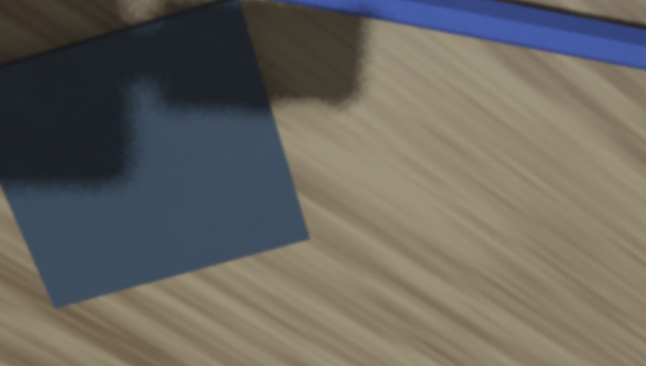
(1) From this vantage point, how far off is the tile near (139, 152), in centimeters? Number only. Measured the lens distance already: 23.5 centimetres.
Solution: 23.5
